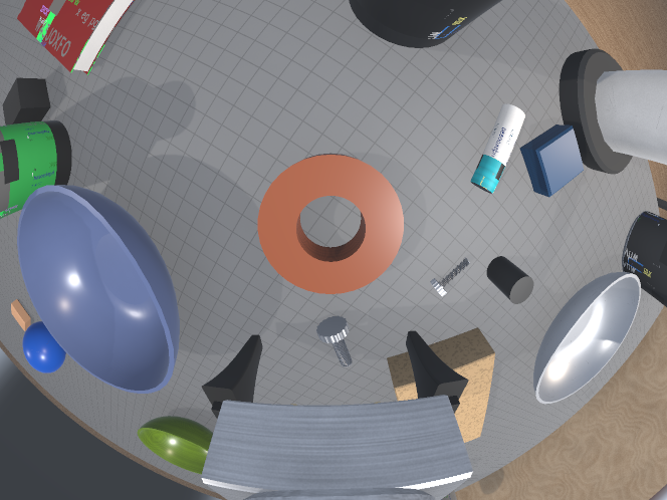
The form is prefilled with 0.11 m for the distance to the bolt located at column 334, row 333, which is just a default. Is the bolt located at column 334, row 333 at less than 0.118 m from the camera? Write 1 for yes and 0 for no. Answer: 0
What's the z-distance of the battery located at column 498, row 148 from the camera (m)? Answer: 0.113
